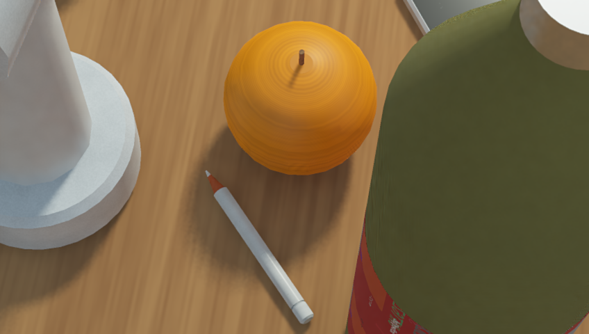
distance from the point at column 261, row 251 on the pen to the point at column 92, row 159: 0.09 m
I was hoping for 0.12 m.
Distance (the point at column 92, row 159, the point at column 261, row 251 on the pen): 0.09 m
